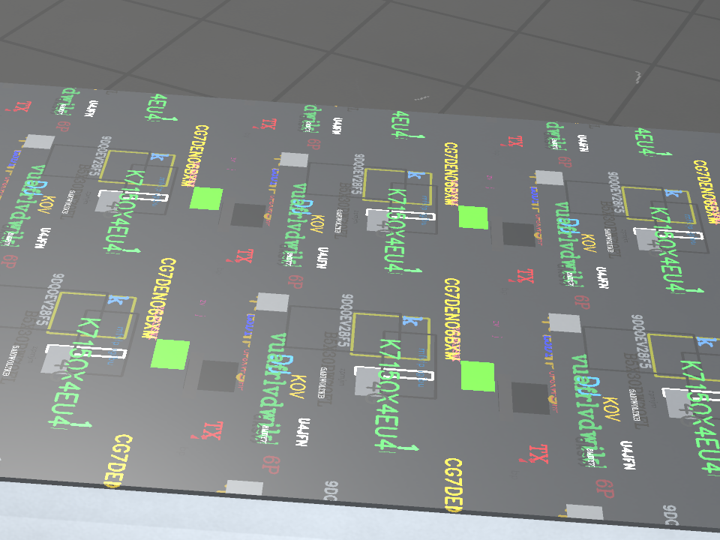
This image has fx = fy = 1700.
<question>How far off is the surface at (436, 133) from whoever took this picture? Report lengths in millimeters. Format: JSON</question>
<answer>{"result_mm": 399}</answer>
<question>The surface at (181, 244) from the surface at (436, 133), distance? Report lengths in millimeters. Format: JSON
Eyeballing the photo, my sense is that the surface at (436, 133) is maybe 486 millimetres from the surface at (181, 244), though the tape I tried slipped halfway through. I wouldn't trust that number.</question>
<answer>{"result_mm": 77}</answer>
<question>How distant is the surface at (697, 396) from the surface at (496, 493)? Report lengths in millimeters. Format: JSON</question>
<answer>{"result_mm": 50}</answer>
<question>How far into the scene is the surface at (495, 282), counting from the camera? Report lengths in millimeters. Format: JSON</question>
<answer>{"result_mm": 347}</answer>
